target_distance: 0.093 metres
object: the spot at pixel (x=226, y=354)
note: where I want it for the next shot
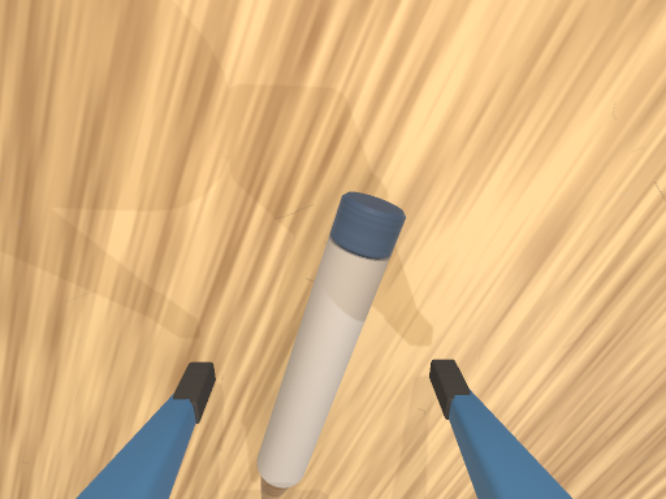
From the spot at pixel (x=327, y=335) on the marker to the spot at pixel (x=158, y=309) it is 0.057 metres.
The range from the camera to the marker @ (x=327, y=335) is 0.098 metres.
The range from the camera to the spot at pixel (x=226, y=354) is 0.122 metres.
